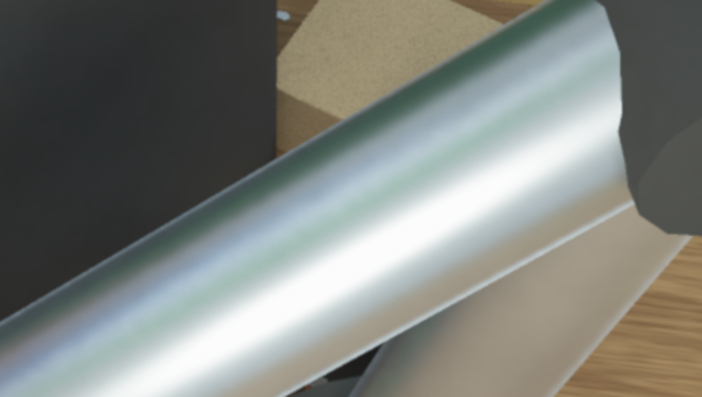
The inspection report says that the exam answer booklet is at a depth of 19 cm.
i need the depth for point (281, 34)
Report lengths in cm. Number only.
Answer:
118
